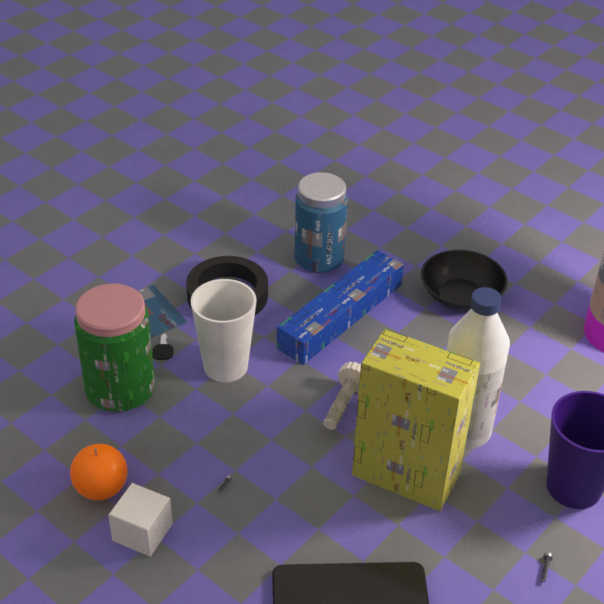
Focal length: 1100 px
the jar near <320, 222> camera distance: 140.4 centimeters
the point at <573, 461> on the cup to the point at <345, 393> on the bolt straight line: 27.4 centimeters
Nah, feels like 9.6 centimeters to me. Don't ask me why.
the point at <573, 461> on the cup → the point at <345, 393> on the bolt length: 27.4 centimeters
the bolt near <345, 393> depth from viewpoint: 126.7 centimeters
